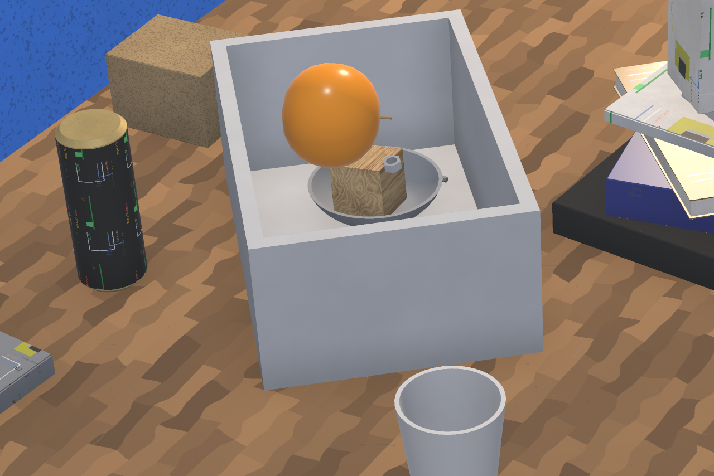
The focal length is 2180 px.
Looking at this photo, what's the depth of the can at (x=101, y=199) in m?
~1.6 meters
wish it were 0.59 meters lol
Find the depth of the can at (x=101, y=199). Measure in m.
~1.6 meters
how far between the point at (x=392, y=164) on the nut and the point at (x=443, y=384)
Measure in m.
~0.29 meters
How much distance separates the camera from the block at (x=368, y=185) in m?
~1.66 meters
